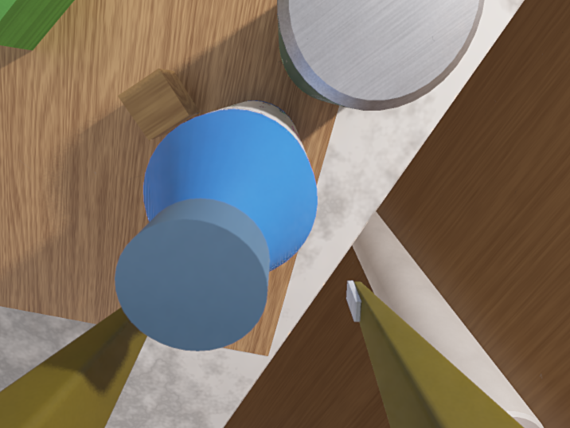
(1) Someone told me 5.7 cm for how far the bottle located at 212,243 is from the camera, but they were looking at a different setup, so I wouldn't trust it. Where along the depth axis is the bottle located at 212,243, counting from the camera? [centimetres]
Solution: Around 6.5 cm.
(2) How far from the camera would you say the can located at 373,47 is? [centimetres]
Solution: Around 12.4 cm.
